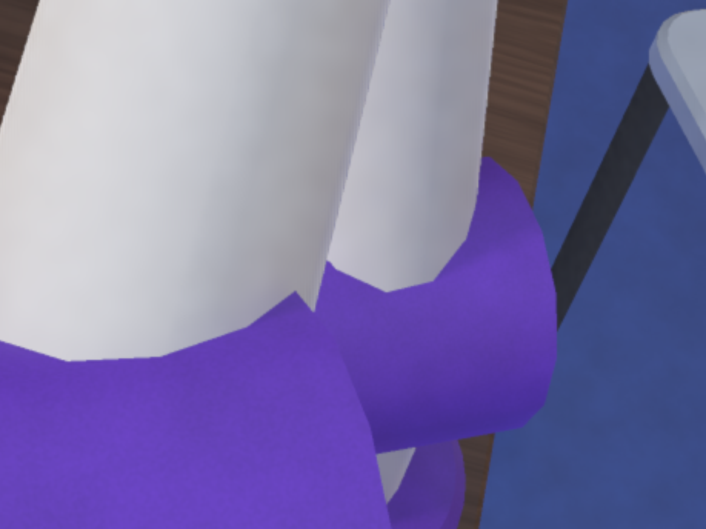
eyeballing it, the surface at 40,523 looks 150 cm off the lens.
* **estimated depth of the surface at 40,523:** 27.6 cm
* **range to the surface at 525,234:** 51.2 cm
